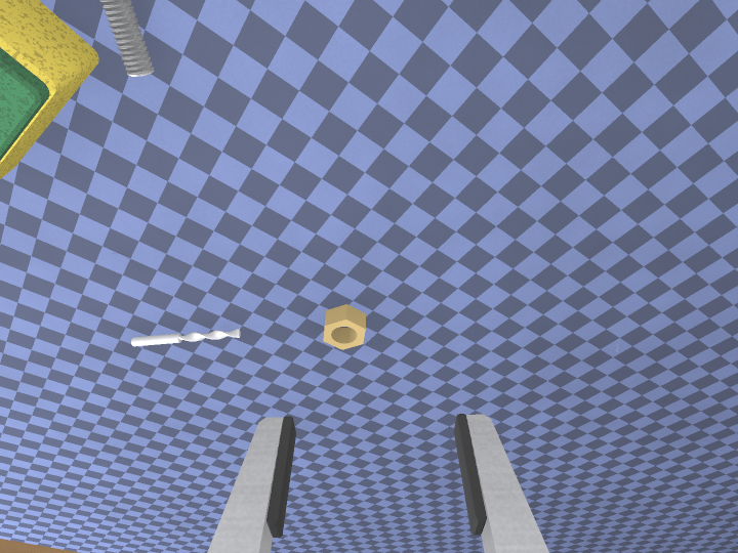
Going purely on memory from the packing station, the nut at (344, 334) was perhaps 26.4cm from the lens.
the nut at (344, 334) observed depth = 22cm
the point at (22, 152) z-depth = 14.7cm
